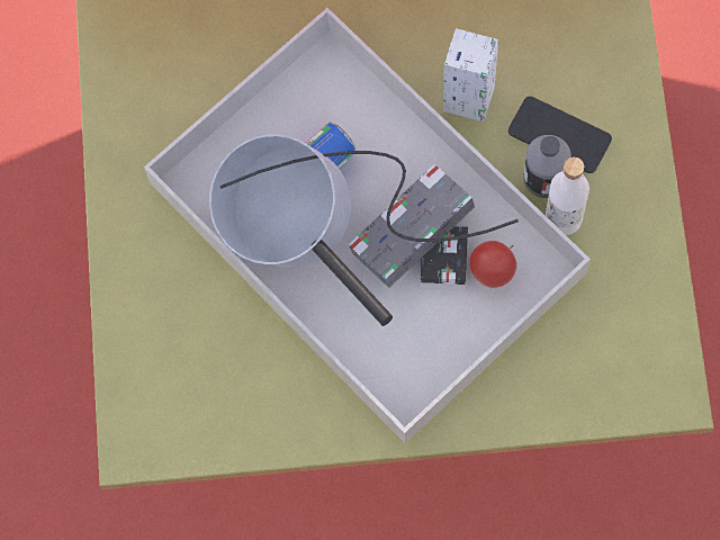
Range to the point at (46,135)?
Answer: About 396 centimeters from the camera.
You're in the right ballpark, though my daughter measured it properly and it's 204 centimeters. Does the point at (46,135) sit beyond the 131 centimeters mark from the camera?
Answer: Yes.
